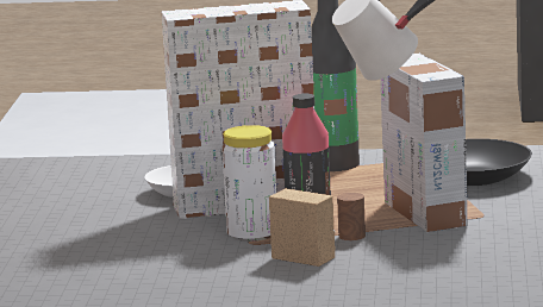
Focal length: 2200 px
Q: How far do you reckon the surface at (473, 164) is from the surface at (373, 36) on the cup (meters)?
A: 0.6
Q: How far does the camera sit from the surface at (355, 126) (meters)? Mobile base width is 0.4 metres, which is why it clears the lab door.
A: 3.3
